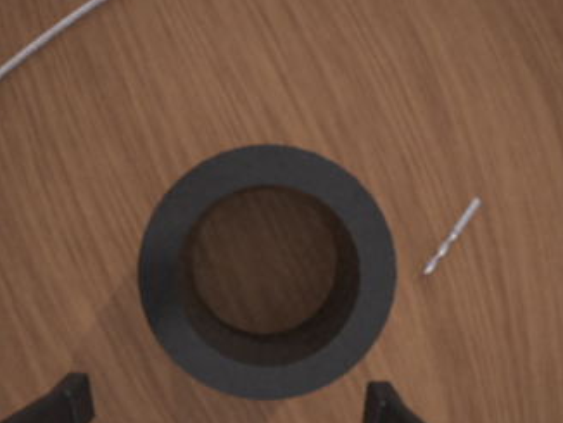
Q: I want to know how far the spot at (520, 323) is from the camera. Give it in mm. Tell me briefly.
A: About 216 millimetres.
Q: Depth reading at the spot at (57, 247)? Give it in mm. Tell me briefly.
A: 195 millimetres or so.
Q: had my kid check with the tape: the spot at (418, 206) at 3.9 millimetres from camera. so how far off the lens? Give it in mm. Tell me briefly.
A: 3.9 millimetres can't be right. It looks like about 210 millimetres.
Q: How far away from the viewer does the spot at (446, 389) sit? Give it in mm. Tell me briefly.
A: The depth is 212 millimetres.
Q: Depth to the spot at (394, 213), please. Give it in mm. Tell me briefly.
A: 209 millimetres, roughly.
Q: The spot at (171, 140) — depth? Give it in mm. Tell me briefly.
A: Roughly 200 millimetres from the viewpoint.
